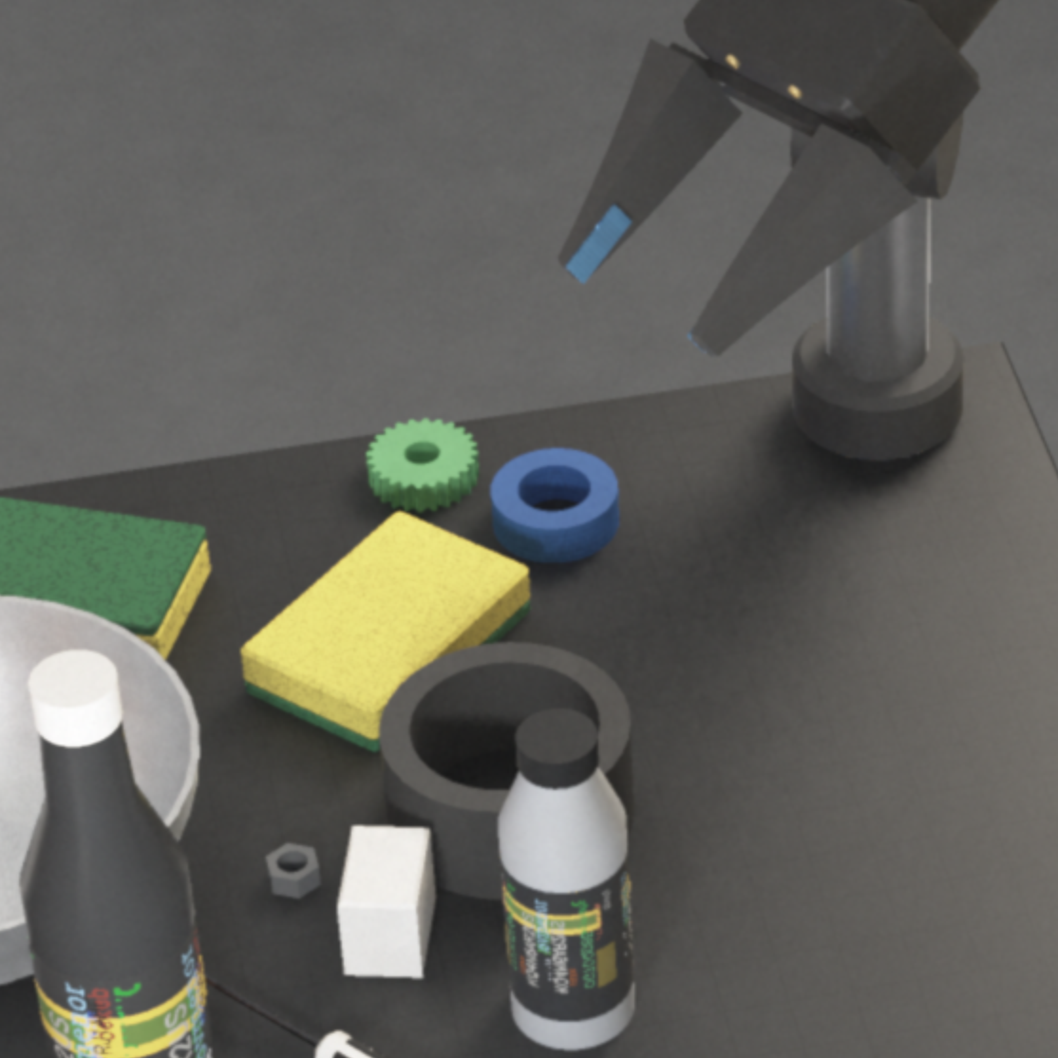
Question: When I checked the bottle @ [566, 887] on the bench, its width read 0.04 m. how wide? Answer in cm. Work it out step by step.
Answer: Real span = 4.0 cm (from the question)
There's nothing to calculate: the width is 4.0 cm.
